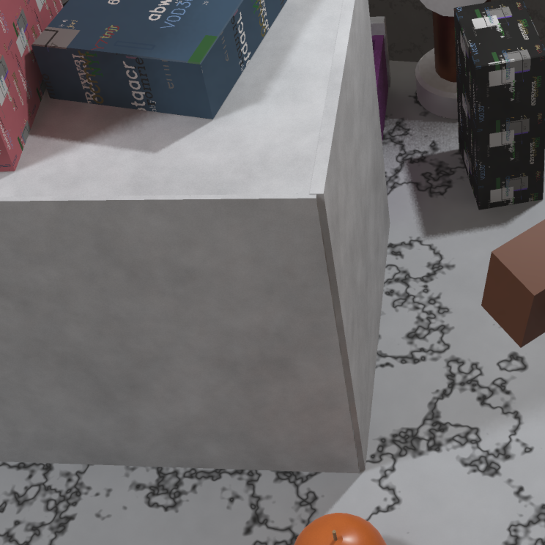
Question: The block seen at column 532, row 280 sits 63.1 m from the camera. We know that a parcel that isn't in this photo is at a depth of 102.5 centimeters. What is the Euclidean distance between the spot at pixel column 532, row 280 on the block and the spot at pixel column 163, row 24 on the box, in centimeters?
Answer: 30.9 centimeters.

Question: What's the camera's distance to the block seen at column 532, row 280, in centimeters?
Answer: That 63.1 m doesn't fit this picture. I'd estimate 63.1 centimeters.

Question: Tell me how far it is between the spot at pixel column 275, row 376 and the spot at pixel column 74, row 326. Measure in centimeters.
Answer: 14.9 centimeters.

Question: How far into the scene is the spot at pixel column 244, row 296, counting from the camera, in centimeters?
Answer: 76.7 centimeters.

